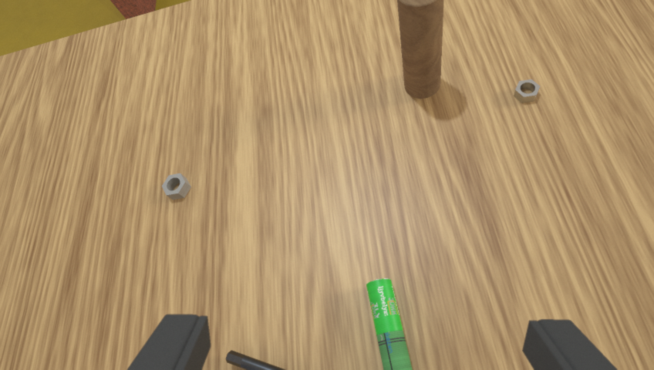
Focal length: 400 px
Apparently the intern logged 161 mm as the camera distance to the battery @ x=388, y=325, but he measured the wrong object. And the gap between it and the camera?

About 205 mm from the camera.

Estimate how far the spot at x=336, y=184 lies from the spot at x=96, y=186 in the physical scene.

Looks like 192 mm.

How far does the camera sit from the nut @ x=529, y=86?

The depth is 258 mm.

